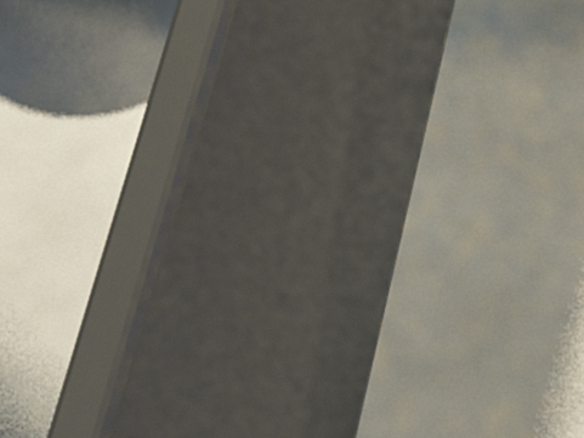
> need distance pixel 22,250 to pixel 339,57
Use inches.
approx. 14 in
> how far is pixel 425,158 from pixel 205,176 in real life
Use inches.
approx. 20.9 in
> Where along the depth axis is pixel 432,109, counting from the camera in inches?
approx. 42.8 in
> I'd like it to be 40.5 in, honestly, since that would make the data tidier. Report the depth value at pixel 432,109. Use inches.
approx. 42.8 in
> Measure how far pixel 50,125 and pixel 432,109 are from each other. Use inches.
approx. 5.2 in
